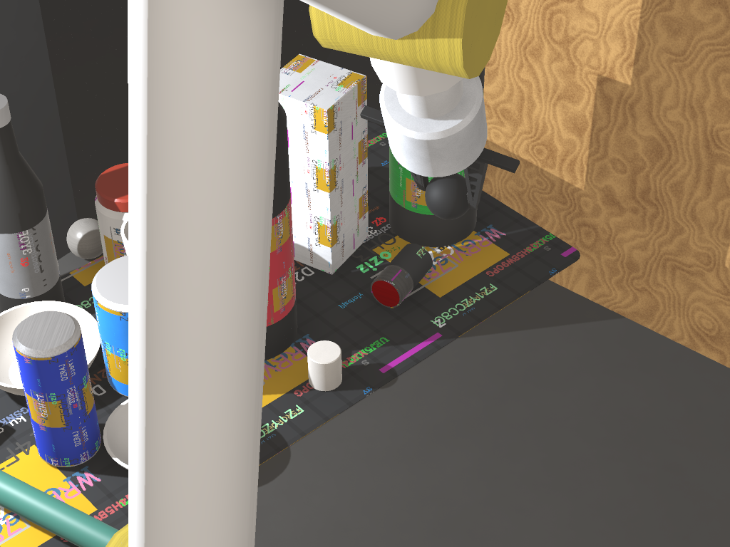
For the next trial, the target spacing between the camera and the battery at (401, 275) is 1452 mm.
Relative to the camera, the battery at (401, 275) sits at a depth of 1310 mm.
